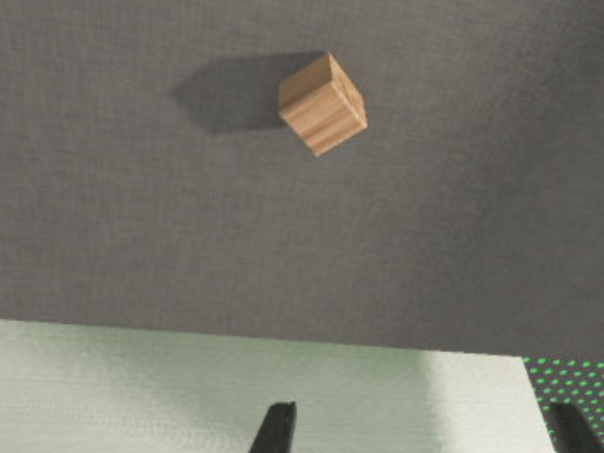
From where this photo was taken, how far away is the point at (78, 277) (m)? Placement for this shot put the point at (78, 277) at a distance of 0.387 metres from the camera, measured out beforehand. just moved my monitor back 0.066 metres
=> 0.387 metres
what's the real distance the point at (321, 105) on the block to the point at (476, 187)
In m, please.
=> ~0.128 metres
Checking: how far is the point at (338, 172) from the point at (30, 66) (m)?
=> ~0.162 metres
